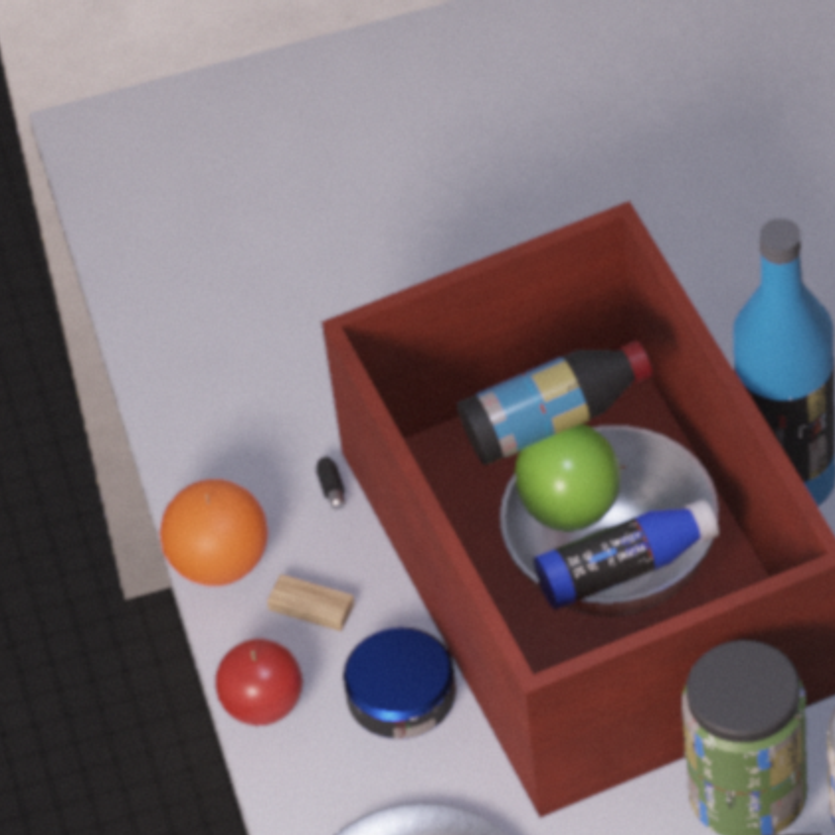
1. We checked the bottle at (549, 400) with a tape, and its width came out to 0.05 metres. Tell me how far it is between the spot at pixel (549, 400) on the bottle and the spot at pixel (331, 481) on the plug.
0.24 metres
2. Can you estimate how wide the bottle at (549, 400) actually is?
0.05 metres
